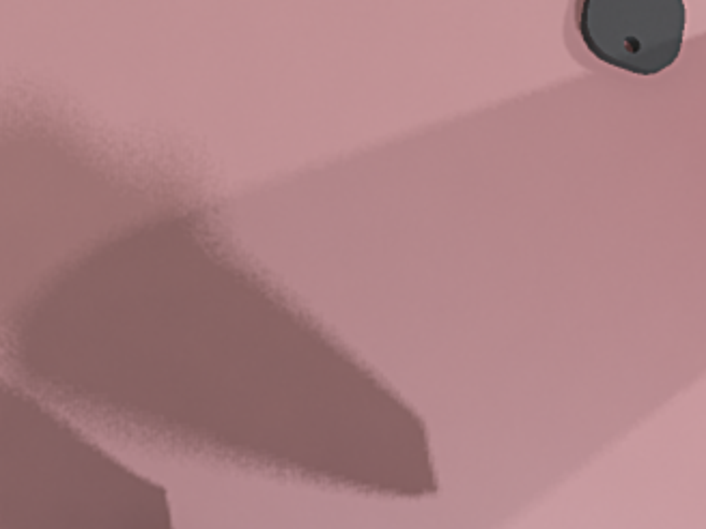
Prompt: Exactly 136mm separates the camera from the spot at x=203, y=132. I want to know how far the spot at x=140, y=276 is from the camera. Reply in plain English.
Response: The camera sees the spot at x=140, y=276 at a depth of 131mm.

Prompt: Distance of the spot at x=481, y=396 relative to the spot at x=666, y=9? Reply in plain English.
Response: The distance from the spot at x=666, y=9 to the spot at x=481, y=396 is 83mm.

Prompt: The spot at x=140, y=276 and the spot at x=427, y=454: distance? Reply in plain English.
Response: The spot at x=140, y=276 and the spot at x=427, y=454 are 54mm apart.

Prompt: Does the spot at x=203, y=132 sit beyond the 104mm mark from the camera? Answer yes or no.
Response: yes

